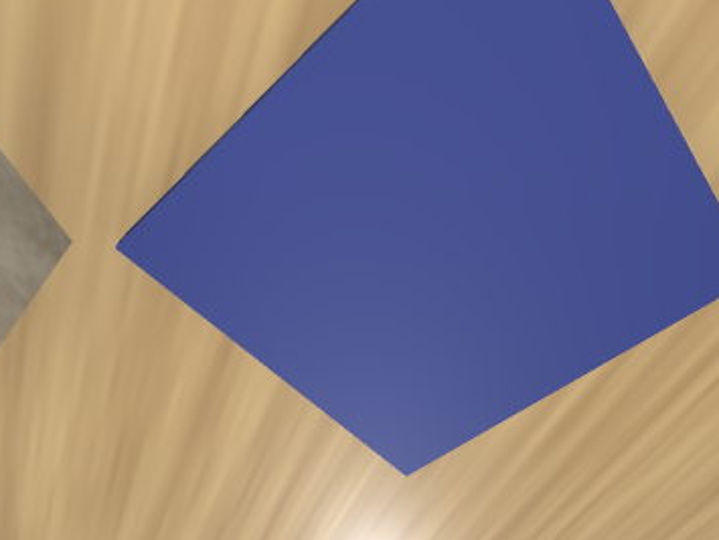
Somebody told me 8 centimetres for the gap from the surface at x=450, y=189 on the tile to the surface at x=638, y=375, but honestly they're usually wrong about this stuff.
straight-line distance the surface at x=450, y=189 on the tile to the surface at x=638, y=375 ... 6 centimetres.
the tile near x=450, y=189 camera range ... 10 centimetres.
